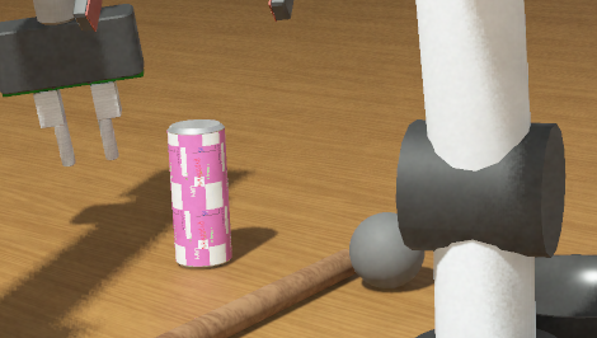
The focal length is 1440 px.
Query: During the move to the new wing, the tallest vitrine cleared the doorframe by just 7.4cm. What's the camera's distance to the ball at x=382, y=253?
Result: approx. 122.6cm
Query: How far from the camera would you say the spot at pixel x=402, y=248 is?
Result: approx. 122.7cm
